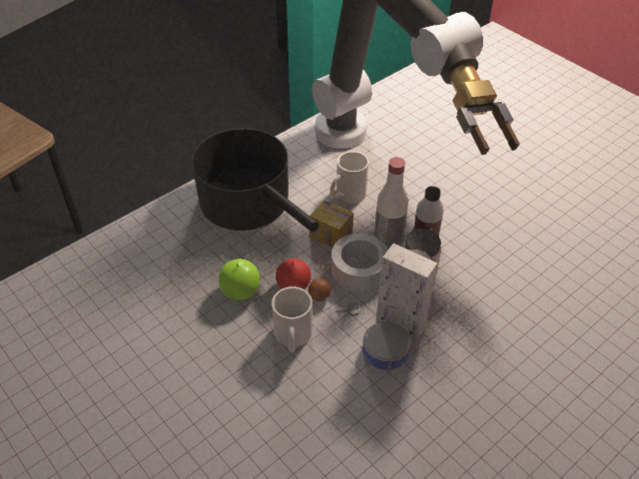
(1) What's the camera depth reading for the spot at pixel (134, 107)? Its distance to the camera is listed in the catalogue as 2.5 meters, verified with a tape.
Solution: 2.5 meters
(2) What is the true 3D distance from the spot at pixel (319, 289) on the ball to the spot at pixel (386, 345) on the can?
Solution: 0.13 meters
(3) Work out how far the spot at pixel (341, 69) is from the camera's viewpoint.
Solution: 1.16 meters
